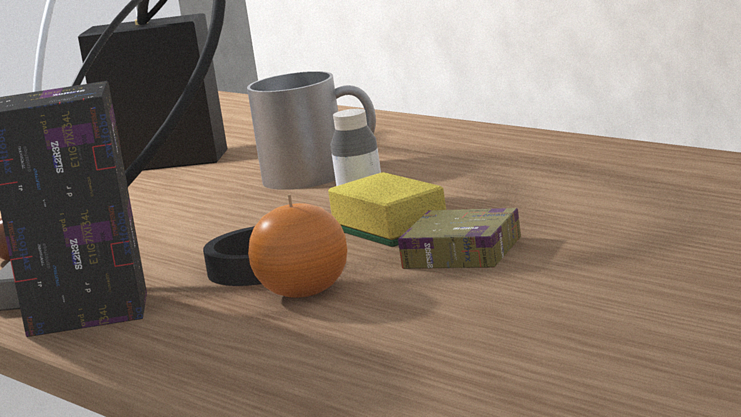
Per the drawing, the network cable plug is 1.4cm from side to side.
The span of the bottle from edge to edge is 4cm.
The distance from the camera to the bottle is 156cm.
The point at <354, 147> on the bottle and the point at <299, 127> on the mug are 13cm apart.
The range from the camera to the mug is 167cm.
